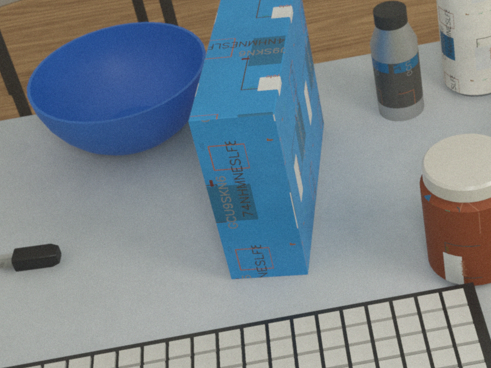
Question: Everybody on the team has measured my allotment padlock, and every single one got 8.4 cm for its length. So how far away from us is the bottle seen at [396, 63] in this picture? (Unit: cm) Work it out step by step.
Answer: Real span ~ 11.3 cm
Edge pixels: (388, 1), (403, 120)
Apparent span = sqrt((403 - 388)**2 + (120 - 1)**2) = 120 px
Focal length ~ 1110 px
Depth = focal length * real span / apparent span = 1110 * 11.3 / 120 = 104.5 cm
